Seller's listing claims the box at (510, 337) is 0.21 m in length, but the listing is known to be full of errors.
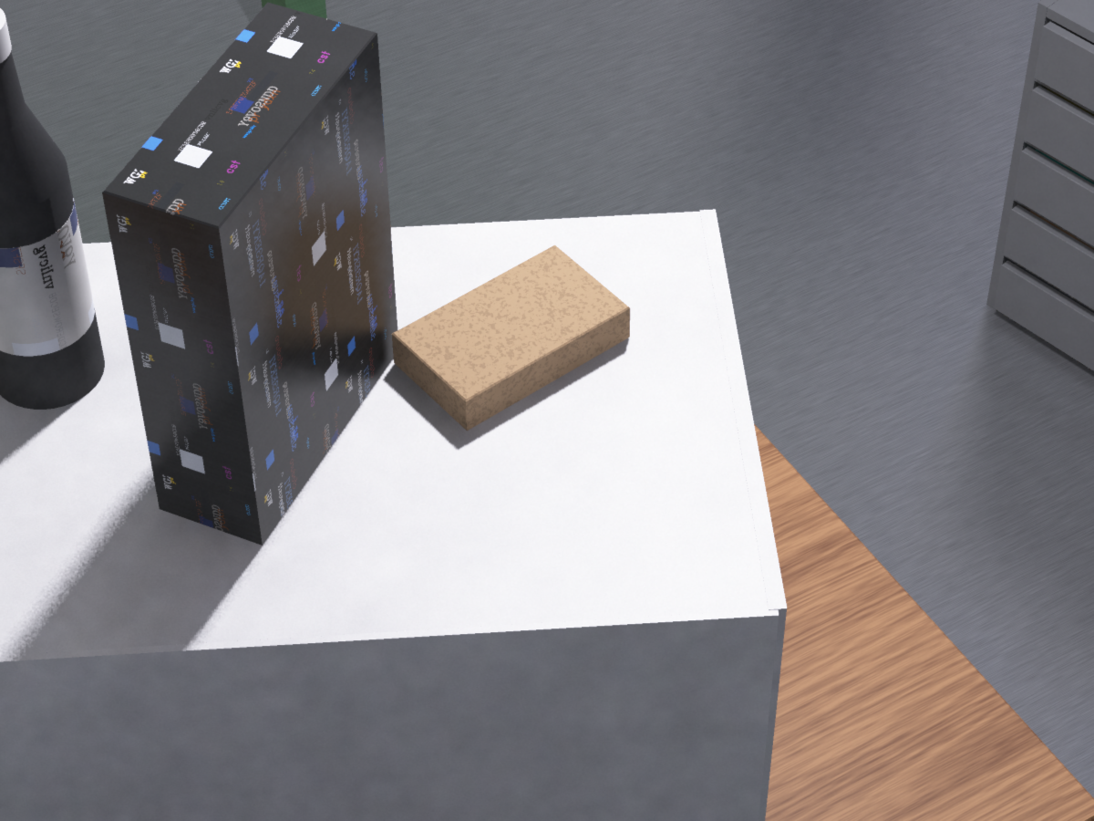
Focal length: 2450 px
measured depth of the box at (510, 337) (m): 1.29
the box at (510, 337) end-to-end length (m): 0.11
